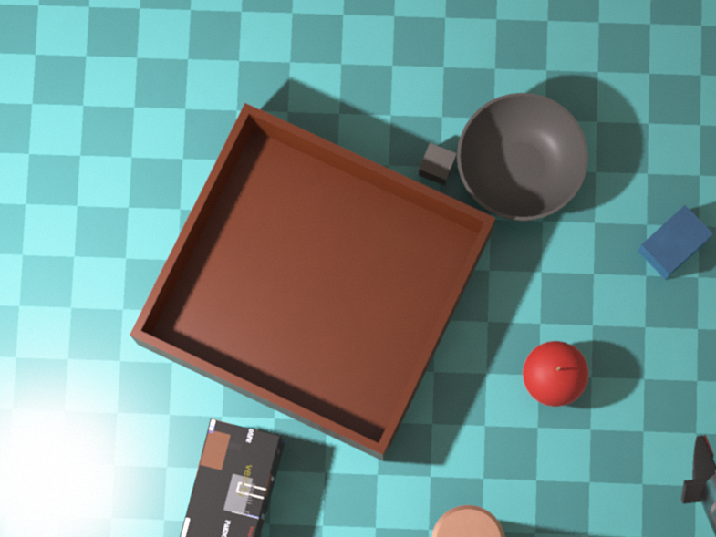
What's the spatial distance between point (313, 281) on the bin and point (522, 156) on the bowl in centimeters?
24 cm
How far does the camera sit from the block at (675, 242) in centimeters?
205 cm
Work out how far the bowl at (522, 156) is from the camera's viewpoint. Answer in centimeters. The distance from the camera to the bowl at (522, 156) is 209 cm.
209 cm
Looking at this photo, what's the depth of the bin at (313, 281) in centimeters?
207 cm
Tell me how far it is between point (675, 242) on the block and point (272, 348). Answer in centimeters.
40 cm
